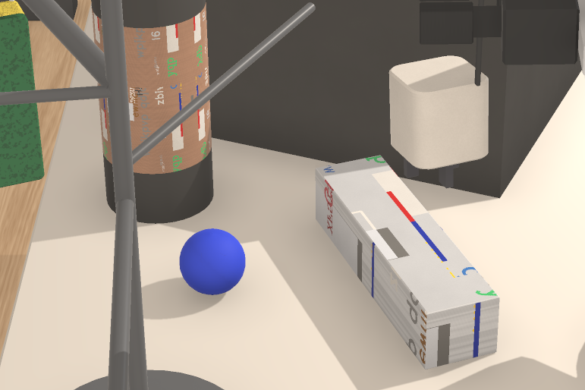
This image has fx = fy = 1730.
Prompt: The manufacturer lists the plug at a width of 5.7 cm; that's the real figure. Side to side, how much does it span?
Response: The width across the plug works out to 5.7 cm.

